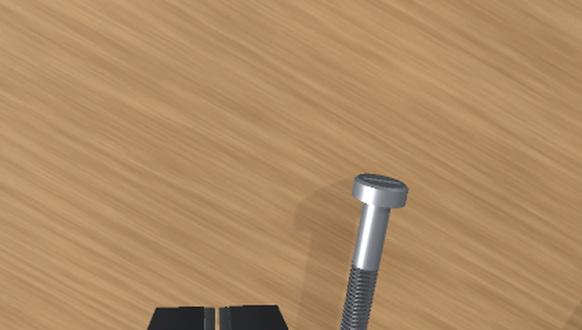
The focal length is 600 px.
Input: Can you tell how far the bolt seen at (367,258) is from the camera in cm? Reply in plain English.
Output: Close to 17.9 cm.
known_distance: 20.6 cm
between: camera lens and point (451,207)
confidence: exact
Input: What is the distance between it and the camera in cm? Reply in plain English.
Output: It's 20.6 cm.
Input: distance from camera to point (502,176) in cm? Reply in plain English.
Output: 20.5 cm.
